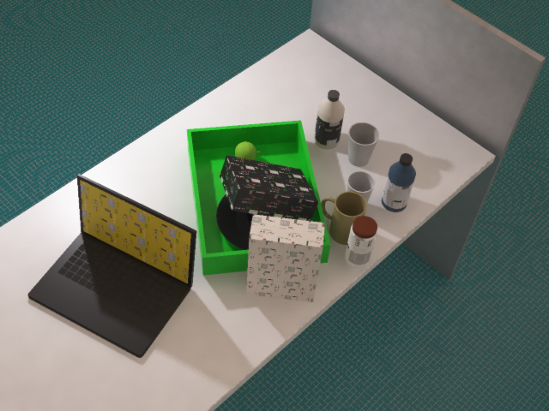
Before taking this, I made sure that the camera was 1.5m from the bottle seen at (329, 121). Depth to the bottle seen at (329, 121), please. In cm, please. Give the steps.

Depth ≈ 150.0 cm (as stated)
There's nothing to calculate: the depth is 150.0 cm.
